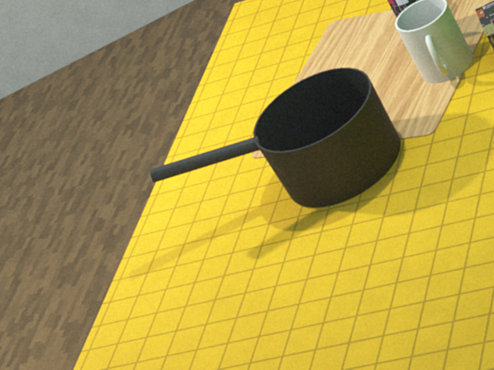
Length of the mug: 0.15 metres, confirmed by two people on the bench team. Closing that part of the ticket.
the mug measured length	0.15 metres
